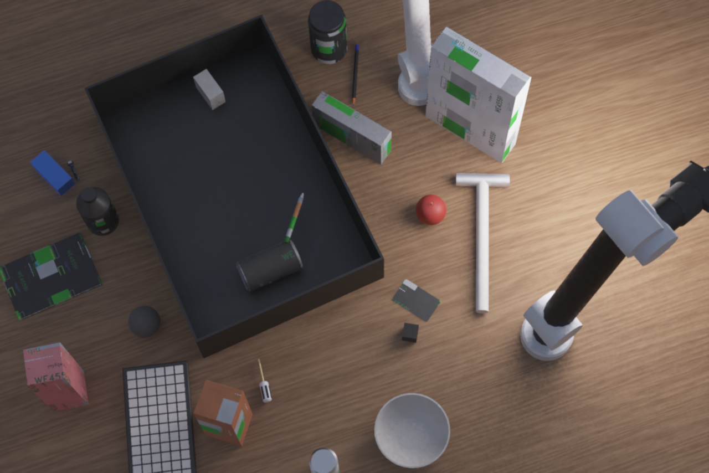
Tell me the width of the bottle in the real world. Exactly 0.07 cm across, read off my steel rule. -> It looks closer to 0.07 metres, so I'd double-check that 0.07 cm.
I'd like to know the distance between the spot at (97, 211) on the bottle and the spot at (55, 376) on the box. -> ~0.38 metres
